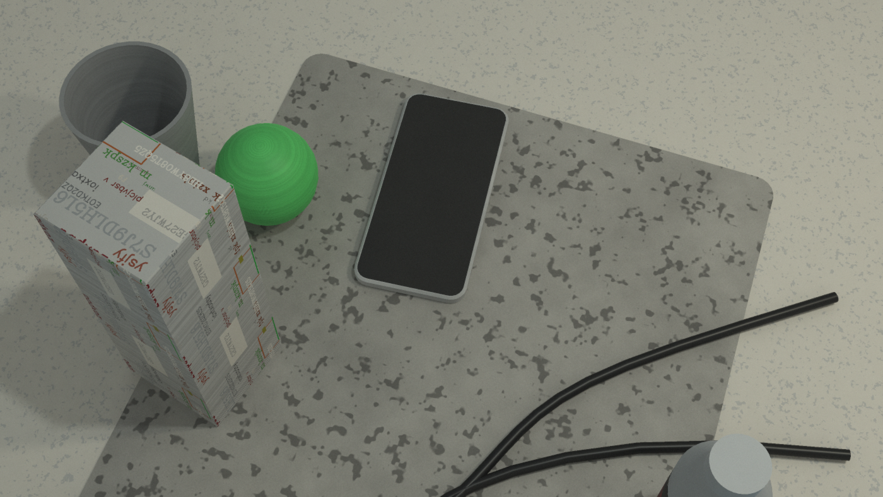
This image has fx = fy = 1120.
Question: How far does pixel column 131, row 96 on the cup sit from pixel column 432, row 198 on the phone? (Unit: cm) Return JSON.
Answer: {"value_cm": 21.1}

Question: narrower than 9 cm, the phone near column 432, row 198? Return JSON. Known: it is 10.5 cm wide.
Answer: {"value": false}

